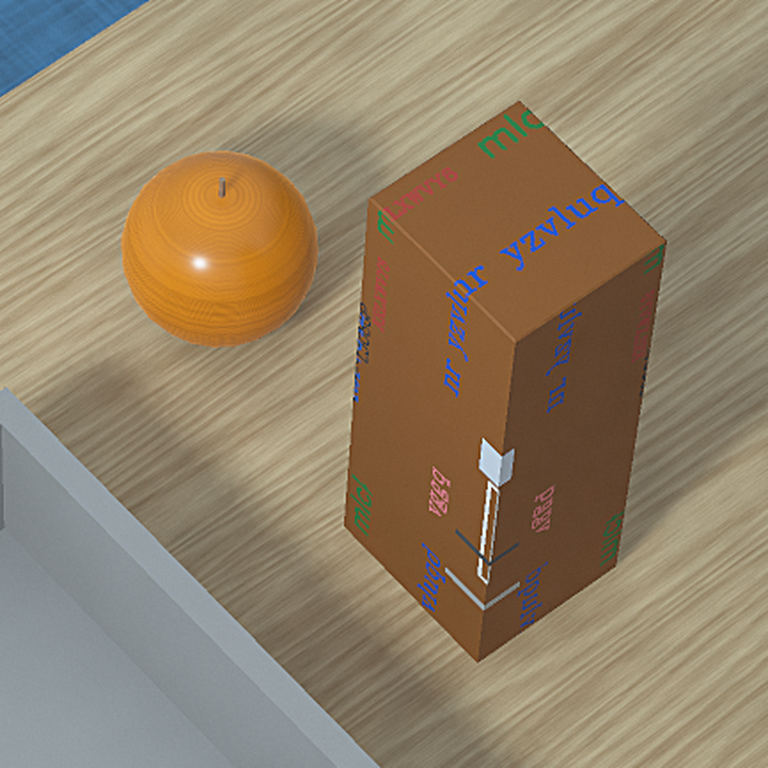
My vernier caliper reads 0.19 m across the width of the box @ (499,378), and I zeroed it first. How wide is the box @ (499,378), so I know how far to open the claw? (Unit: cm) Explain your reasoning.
Actual span = 19.0 cm (as stated)
Answer: 19.0 cm
